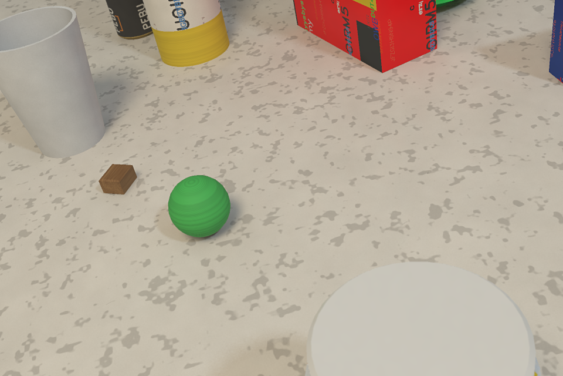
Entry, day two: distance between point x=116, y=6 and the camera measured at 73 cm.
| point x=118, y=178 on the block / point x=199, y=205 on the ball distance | 11 cm |
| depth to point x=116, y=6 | 73 cm |
